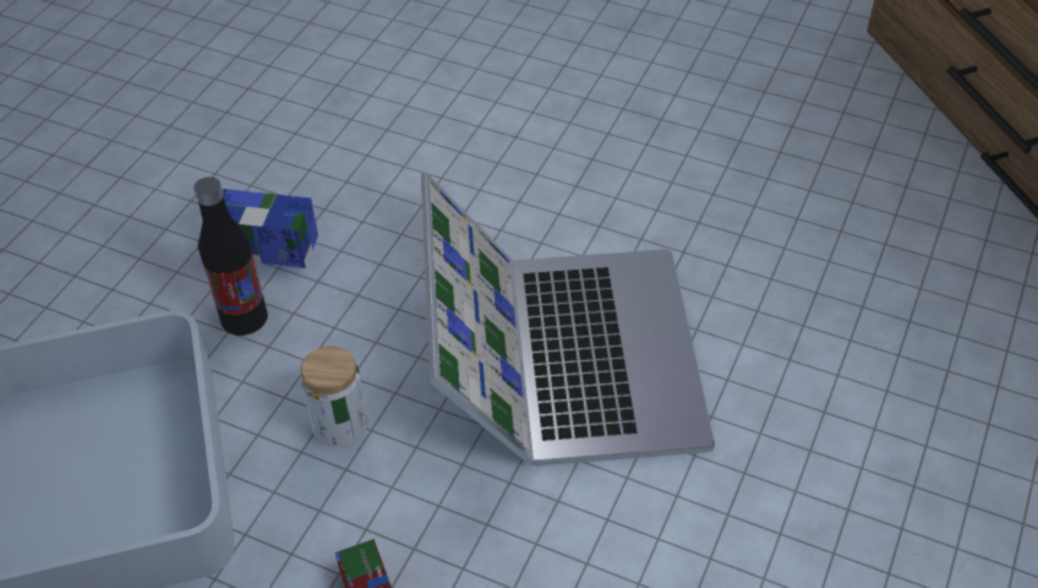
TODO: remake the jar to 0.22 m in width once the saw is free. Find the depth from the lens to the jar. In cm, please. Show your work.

Actual size ~ 6.2 cm
Edge pixels: (306, 401), (361, 390)
Apparent size = sqrt((361 - 306)**2 + (401 - 390)**2) = 56 px
Focal length ~ 1250 px
Depth = focal length * actual size / apparent size = 1250 * 6.2 / 56 = 138.4 cm
